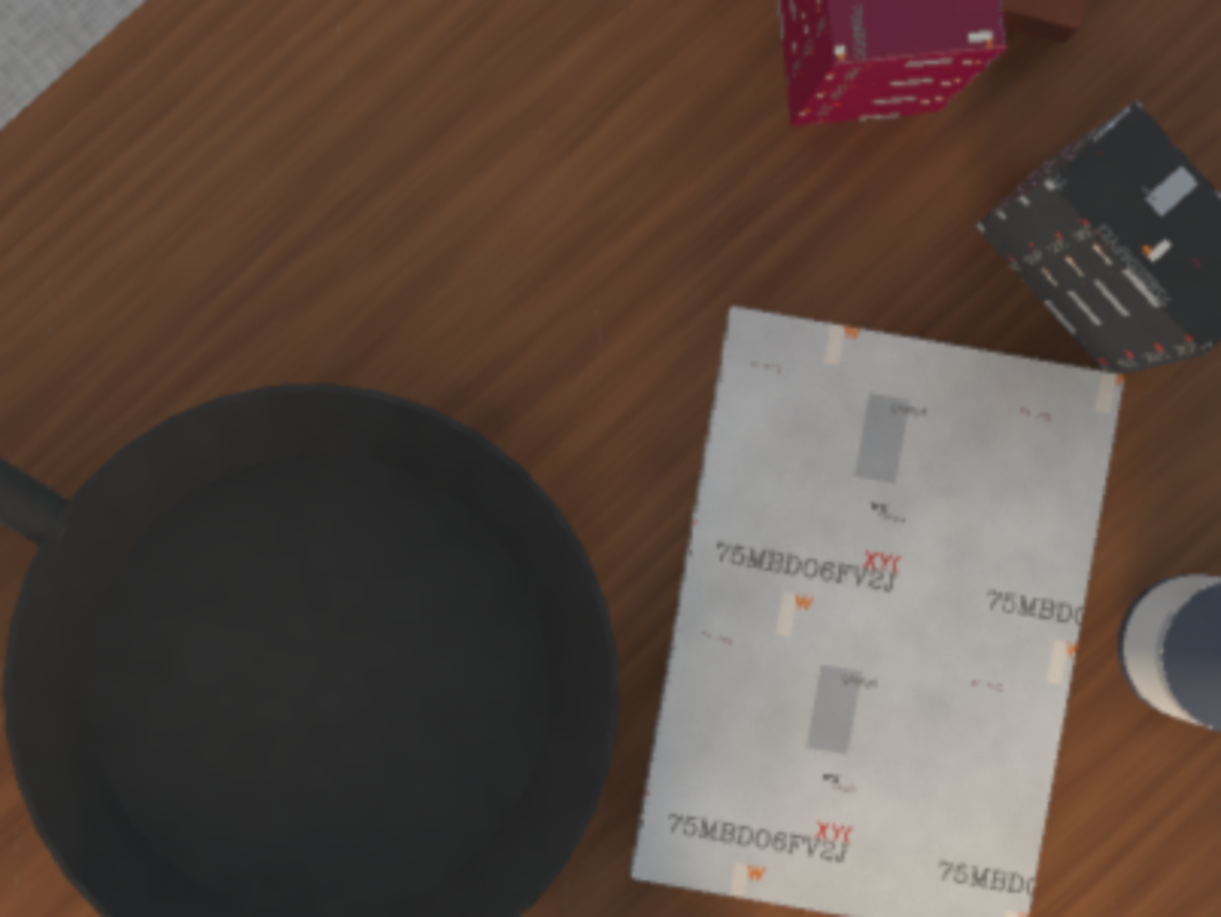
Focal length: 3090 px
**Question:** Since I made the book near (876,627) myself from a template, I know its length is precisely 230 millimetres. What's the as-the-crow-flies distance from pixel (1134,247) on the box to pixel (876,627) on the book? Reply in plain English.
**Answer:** 218 millimetres

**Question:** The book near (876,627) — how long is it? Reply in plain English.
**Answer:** 230 millimetres.

